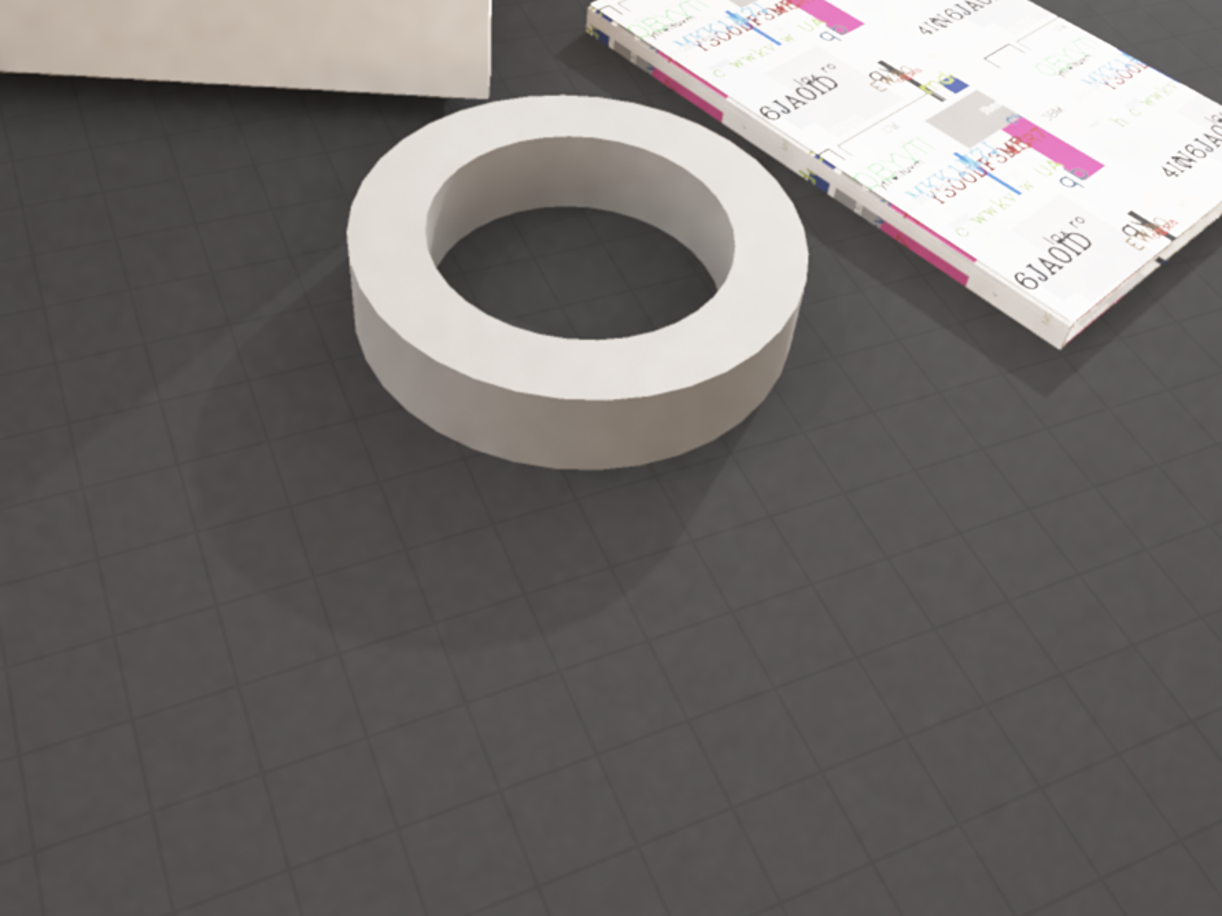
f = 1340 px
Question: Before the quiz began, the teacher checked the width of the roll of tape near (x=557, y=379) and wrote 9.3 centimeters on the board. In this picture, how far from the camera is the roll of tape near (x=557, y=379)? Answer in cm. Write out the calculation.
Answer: Actual size = 9.3 cm (given)
Endpoints: (351, 283), (804, 283)
Size in pixels = 804 - 351 = 453 px
Depth = focal length × actual size / size in pixels = 1340 × 9.3 / 453 = 27.5 cm
